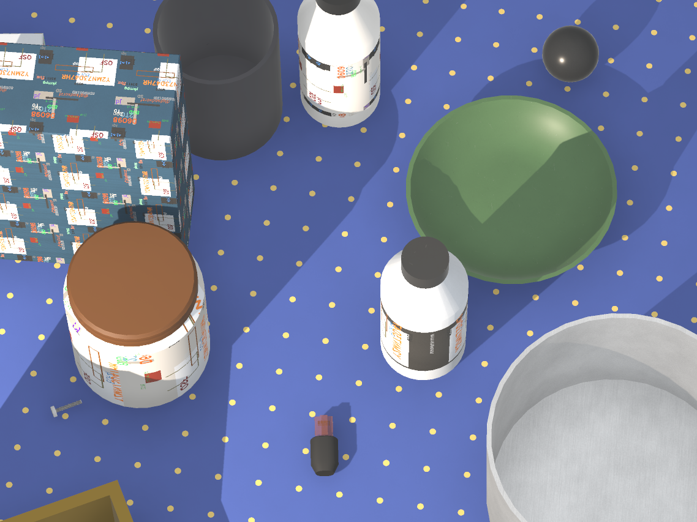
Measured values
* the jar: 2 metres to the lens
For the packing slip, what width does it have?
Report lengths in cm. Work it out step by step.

Depth ~ 200.0 cm, as given
Edges: (68, 327), (205, 301)
Size in the image = sqrt((205 - 68)**2 + (327 - 301)**2) = 139 px
Focal length ~ 3500 px
Physical size = depth * size in the image / focal length = 200.0 * 139 / 3500 = 7.9 cm
